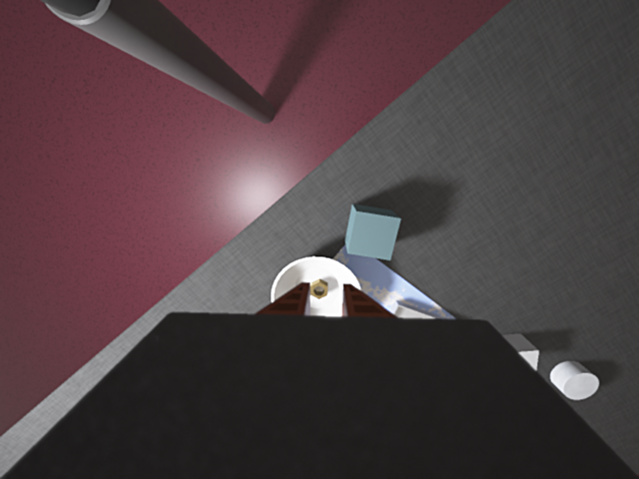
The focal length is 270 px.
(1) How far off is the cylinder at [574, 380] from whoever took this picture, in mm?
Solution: 424
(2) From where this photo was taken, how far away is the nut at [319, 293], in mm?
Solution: 409
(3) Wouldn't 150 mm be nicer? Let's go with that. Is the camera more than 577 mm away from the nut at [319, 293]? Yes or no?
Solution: No
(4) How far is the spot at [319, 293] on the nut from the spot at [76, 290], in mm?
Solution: 1774
